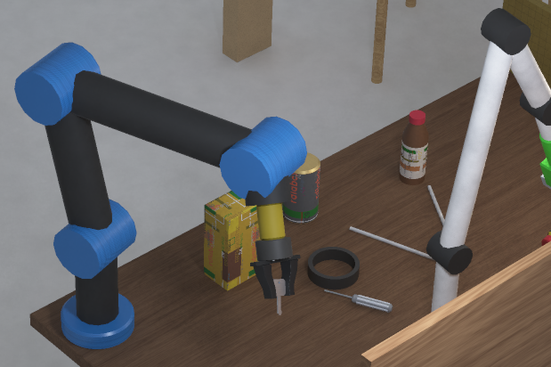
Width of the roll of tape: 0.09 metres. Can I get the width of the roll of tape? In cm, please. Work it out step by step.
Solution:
True span ~ 9.0 cm (as stated)
So the width is 9.0 cm.
